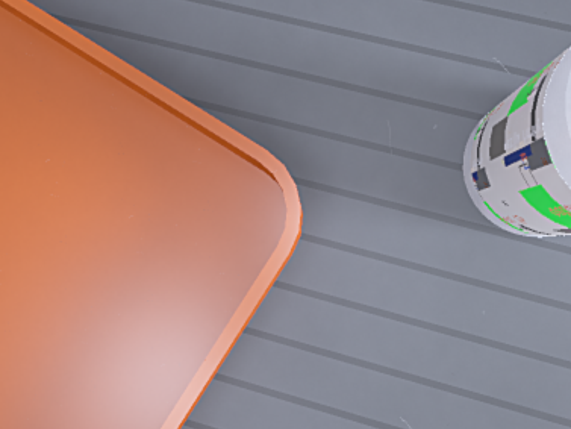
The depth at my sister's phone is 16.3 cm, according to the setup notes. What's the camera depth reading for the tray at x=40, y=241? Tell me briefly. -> Approximately 31.1 cm.
